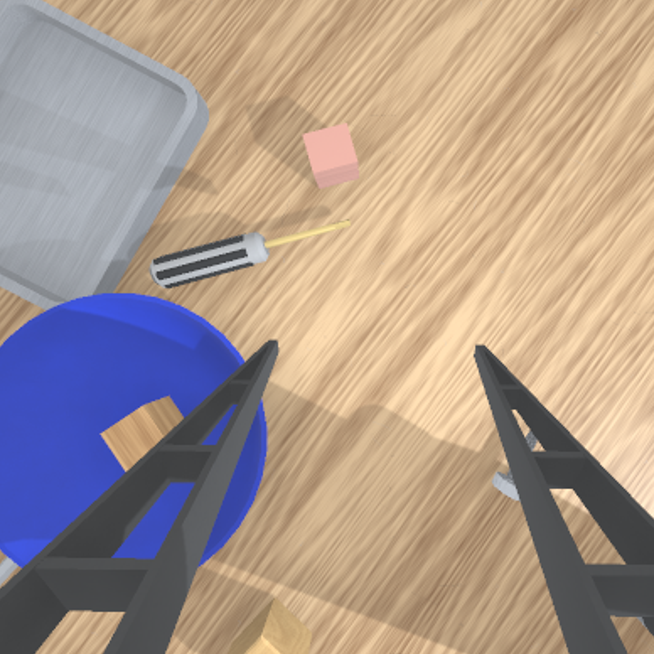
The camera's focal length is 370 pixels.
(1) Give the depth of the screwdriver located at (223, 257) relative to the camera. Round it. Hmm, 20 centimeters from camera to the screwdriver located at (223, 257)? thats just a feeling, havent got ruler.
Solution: approx. 23 centimeters
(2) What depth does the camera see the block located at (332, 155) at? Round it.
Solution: approx. 21 centimeters
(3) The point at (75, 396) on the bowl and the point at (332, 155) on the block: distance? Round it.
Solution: approx. 22 centimeters
